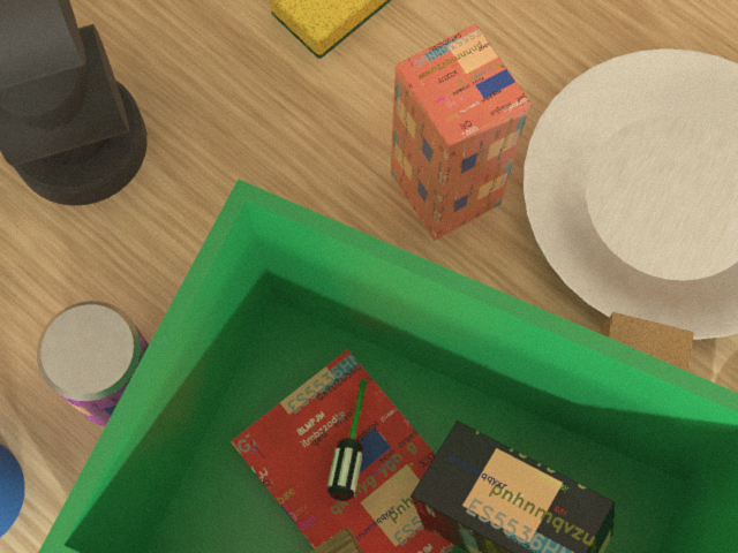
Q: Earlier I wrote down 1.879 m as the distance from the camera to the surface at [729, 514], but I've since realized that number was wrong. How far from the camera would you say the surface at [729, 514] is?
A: 0.712 m
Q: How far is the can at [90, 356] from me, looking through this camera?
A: 0.808 m
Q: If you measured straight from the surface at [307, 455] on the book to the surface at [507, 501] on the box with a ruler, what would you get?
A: 0.18 m
